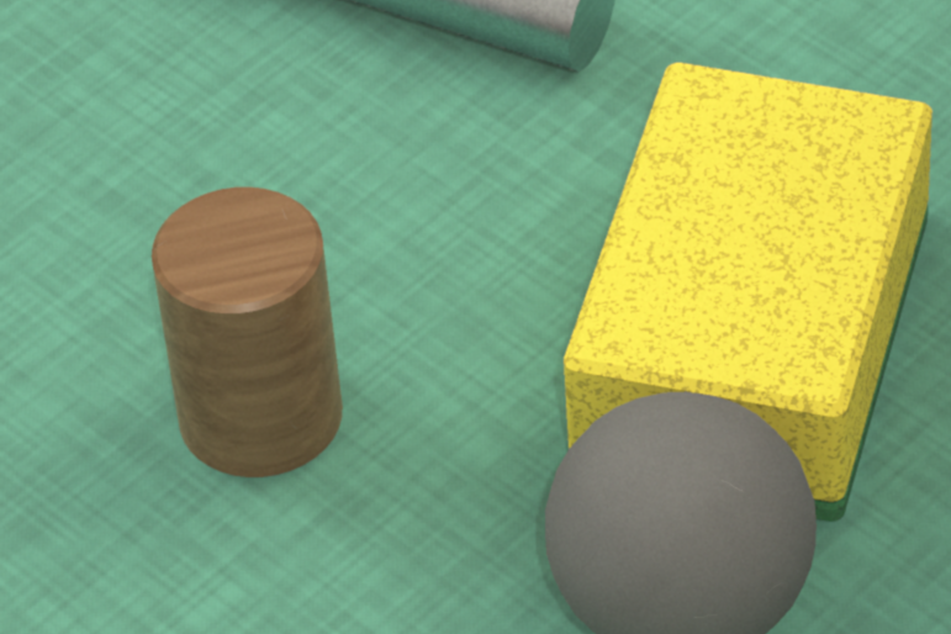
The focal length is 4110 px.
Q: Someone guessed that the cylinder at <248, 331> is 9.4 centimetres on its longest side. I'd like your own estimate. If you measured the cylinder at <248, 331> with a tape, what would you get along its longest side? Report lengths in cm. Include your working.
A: Depth ≈ 89.3 cm
Edge pixels: (228, 188), (269, 475)
Size in the image = √((269 - 228)² + (475 - 188)²) = 290 px
True size = depth × size in the image / focal length = 89.3 × 290 / 4110 = 6.3 cm
